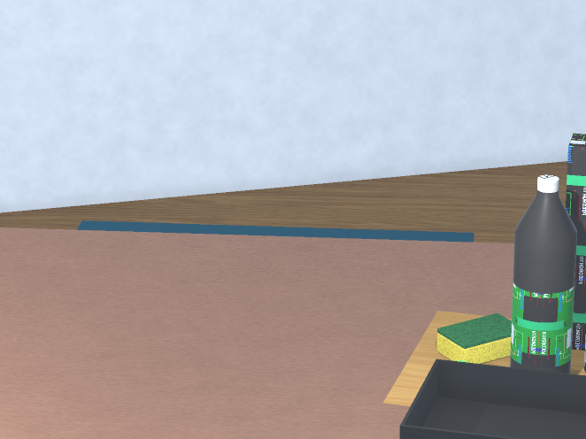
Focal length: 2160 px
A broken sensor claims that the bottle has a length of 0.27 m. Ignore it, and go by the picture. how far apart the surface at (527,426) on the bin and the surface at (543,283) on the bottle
The straight-line distance between the surface at (527,426) on the bin and the surface at (543,283) on the bottle is 0.2 m.
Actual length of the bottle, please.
The span of the bottle along its longest direction is 0.28 m.
